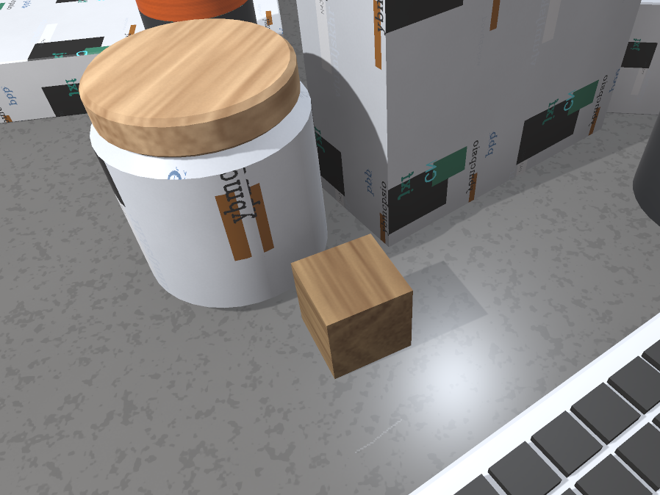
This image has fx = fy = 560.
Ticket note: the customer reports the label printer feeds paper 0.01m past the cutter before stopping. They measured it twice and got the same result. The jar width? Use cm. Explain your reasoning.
Distance ≈ 21.0 cm
Edges: (112, 187), (315, 138)
Span in pixels = √((315 − 112)² + (187 − 138)²) = 209 px
Actual span = distance × span in pixels / focal length = 21.0 × 209 / 560 = 7.8 cm
